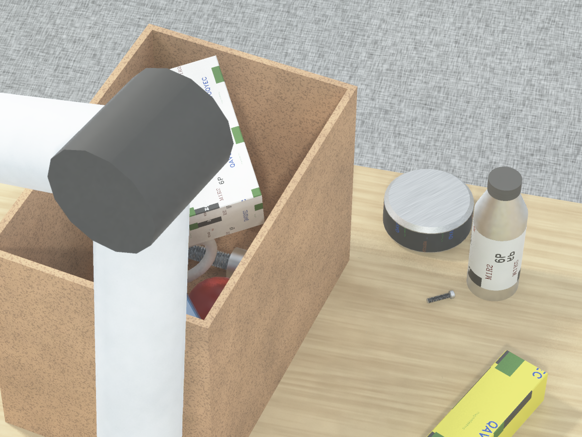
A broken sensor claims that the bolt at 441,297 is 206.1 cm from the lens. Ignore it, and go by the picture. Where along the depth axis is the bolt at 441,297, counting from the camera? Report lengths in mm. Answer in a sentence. The depth of the bolt at 441,297 is 1833 mm.
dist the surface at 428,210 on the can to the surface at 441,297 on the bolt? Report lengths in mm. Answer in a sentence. Between the surface at 428,210 on the can and the surface at 441,297 on the bolt, the distance is 88 mm.
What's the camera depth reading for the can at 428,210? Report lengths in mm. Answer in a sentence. The can at 428,210 sits 1868 mm from the camera.
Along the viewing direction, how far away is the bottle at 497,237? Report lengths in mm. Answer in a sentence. Seen from the camera, the bottle at 497,237 lies at a depth of 1776 mm.
